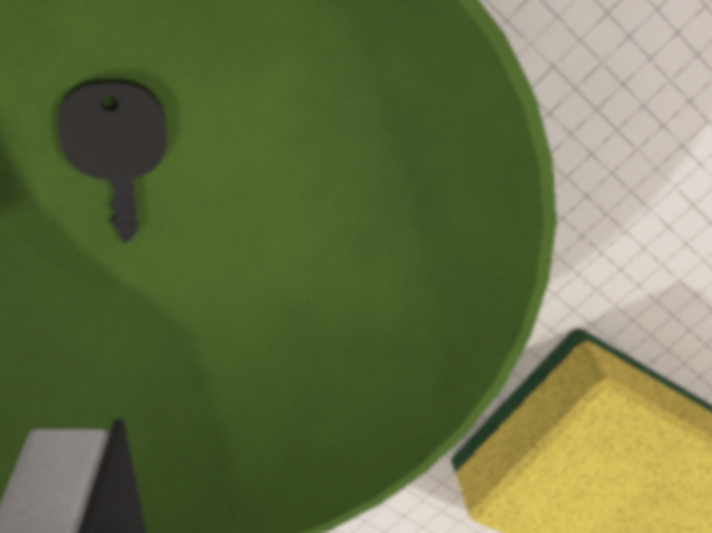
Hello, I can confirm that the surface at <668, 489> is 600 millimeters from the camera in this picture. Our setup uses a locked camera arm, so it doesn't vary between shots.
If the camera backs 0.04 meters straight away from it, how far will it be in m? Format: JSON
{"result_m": 0.64}
